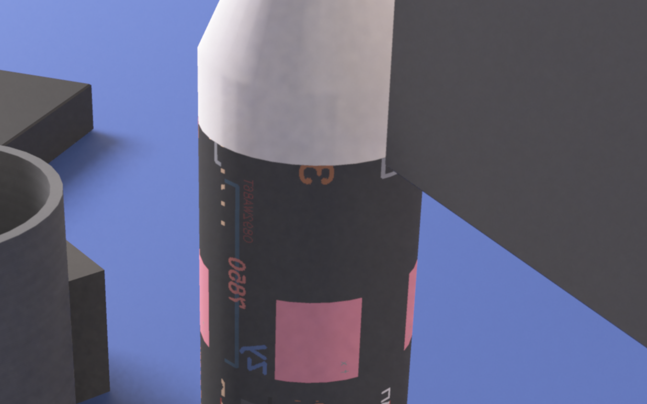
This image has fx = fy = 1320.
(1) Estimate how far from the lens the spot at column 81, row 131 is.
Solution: roughly 601 mm
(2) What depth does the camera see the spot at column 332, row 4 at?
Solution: roughly 307 mm
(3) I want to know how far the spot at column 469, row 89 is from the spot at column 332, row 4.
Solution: roughly 53 mm
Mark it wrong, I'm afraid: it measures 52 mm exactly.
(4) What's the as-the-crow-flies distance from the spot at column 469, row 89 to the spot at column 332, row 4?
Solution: 52 mm
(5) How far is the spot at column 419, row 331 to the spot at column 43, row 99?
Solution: roughly 216 mm
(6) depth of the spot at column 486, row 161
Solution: roughly 264 mm
